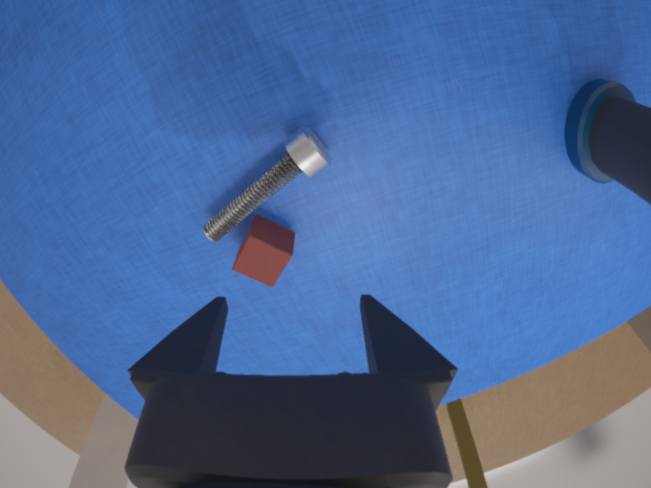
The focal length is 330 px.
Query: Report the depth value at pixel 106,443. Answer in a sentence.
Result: Seen from the camera, pixel 106,443 lies at a depth of 21.2 inches.
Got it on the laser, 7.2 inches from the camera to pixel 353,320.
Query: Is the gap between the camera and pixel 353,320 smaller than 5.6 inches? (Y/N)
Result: N
